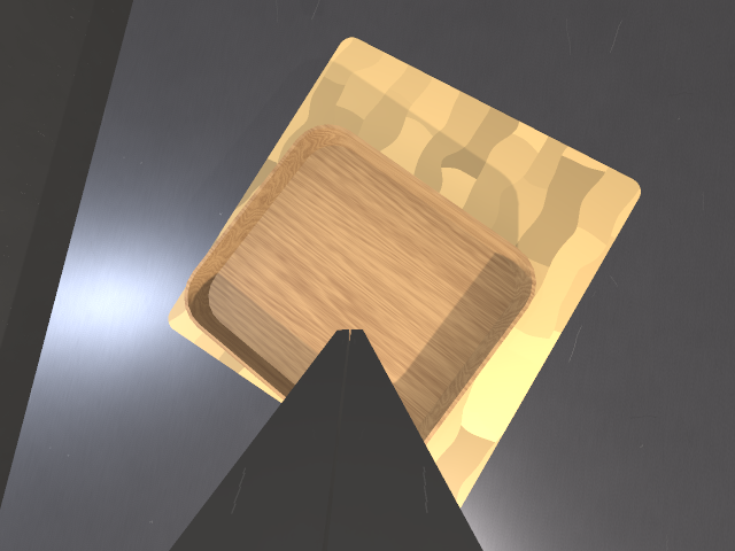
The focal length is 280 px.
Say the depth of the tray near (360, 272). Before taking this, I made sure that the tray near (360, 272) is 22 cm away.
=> 22 cm
